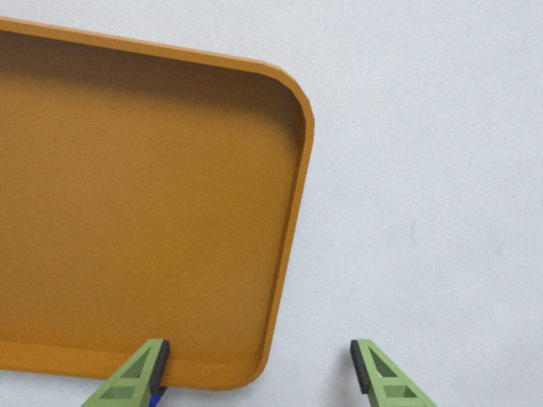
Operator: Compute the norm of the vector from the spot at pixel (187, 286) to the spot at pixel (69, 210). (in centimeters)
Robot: 4.1 cm
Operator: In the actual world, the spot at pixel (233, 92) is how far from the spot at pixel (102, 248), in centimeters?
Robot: 6.2 cm
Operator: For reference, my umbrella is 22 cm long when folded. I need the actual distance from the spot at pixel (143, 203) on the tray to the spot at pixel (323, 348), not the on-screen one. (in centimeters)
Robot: 8 cm
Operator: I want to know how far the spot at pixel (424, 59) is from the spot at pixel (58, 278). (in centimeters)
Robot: 12.4 cm
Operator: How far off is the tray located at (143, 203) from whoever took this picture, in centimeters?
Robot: 11.4 cm
